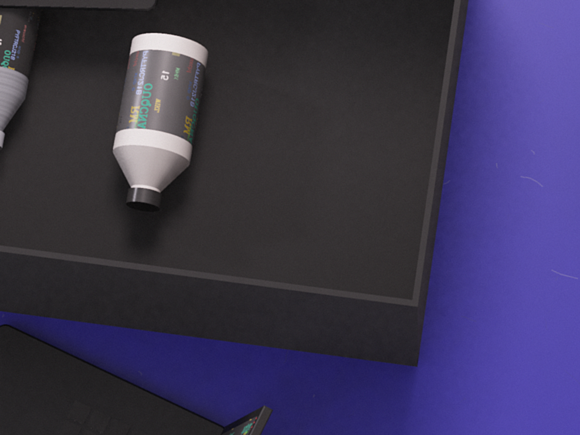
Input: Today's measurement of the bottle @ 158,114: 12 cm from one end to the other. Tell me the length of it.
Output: 12 cm
